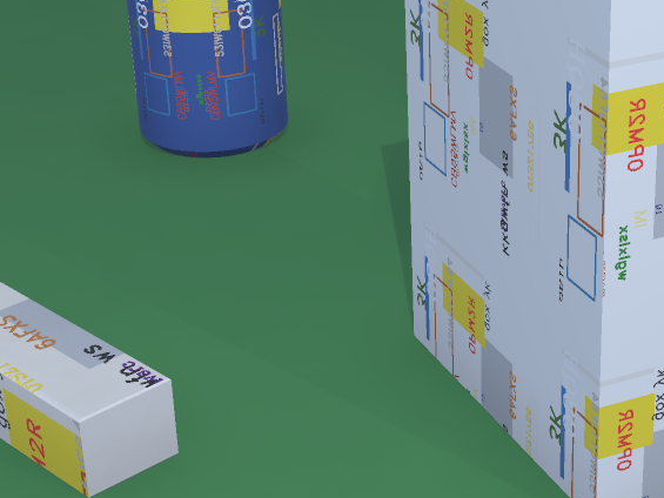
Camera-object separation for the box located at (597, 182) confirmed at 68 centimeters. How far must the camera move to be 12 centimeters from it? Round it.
That comes to 56 centimeters.

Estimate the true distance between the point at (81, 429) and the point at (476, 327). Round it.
19 centimeters

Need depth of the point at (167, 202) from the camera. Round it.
That's 105 centimeters.

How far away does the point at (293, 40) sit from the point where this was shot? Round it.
130 centimeters from the camera.

